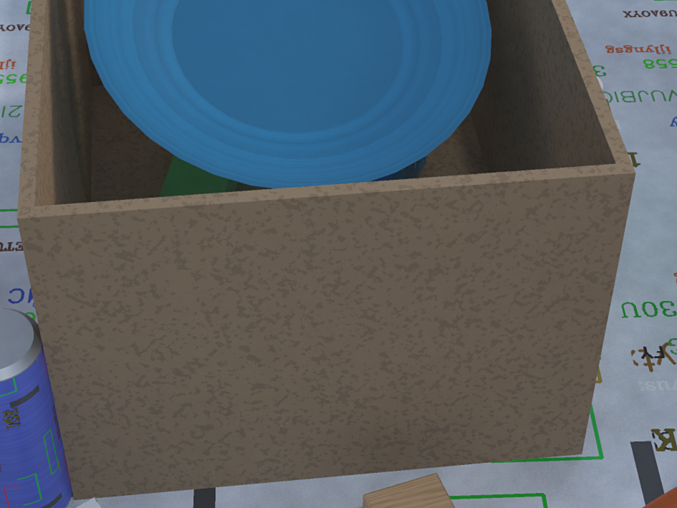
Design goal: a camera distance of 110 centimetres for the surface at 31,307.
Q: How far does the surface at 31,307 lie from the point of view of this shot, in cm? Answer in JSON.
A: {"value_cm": 94.7}
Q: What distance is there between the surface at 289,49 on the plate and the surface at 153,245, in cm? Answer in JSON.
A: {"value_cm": 20.1}
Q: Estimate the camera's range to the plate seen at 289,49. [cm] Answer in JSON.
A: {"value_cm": 85.6}
